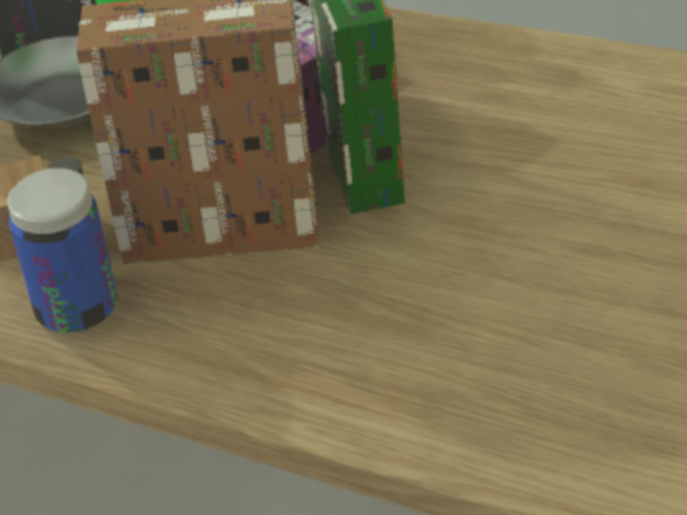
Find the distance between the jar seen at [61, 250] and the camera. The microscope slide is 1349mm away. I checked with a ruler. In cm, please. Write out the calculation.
Physical size ≈ 12.3 cm
Edges: (42, 172), (82, 330)
Size in pixels = √((82 - 42)² + (330 - 172)²) = 163 px
Focal length ≈ 1490 px
Depth = focal length × physical size / size in pixels = 1490 × 12.3 / 163 = 112.4 cm
